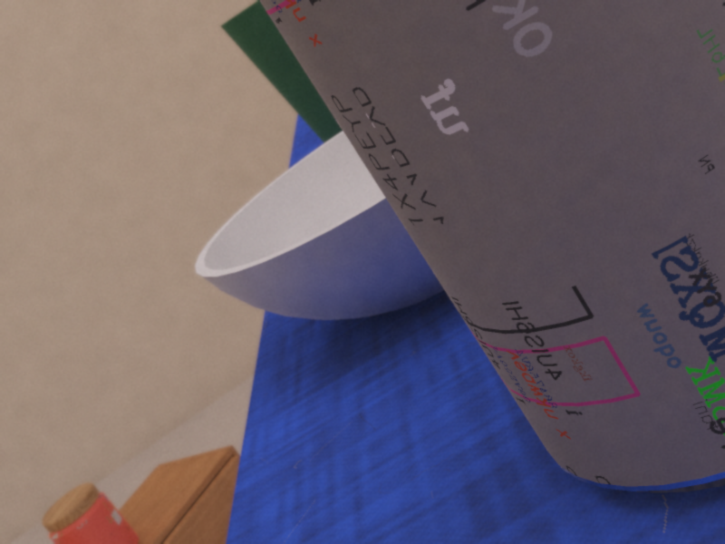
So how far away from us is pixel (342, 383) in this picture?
26.9 centimetres

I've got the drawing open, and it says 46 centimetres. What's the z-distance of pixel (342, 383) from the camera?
46 centimetres

